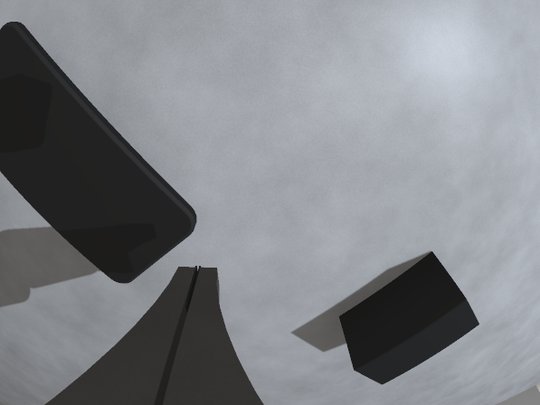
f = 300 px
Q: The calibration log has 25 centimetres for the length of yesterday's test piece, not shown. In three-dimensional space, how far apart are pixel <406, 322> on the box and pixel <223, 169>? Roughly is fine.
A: It comes to 14 centimetres.
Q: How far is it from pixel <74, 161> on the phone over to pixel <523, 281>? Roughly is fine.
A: My estimate is 37 centimetres.
